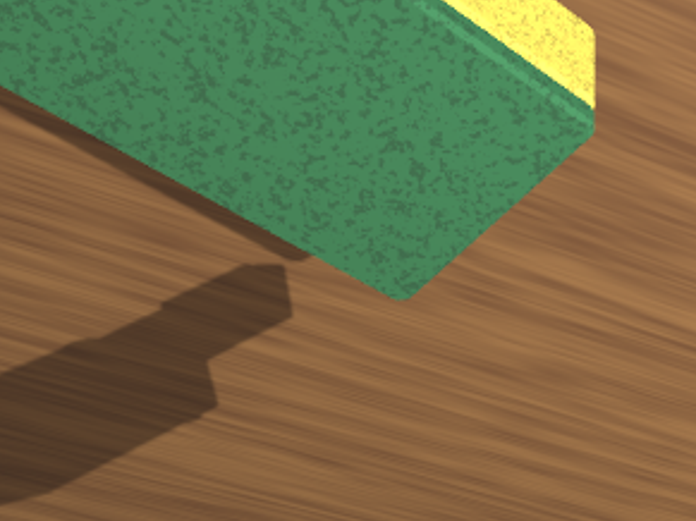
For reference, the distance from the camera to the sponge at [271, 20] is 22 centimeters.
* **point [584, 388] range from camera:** 34.1 centimeters
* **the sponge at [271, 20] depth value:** 22 centimeters
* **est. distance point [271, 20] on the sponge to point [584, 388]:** 17.2 centimeters
